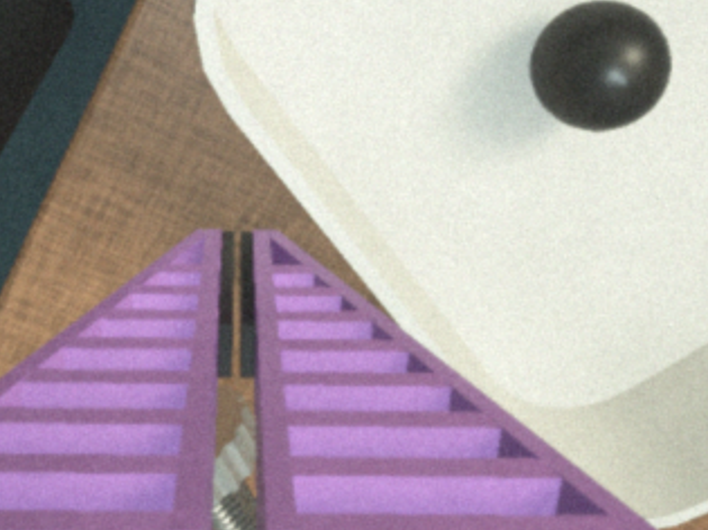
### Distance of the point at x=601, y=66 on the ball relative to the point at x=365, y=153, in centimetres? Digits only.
8

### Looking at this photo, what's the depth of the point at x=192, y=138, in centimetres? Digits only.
28.3

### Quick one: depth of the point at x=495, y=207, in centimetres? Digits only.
31.1

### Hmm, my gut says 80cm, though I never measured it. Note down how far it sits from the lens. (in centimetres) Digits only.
31.1

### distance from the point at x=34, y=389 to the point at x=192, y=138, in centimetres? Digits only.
20.2

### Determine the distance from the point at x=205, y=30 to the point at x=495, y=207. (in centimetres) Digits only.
13.9

